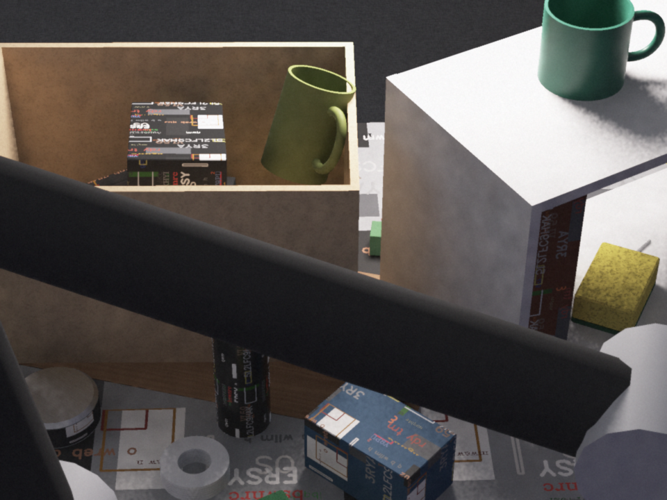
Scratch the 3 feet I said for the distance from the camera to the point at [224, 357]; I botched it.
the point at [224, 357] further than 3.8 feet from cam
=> Yes
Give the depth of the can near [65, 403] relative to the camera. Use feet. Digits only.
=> 4.8
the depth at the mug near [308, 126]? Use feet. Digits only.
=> 5
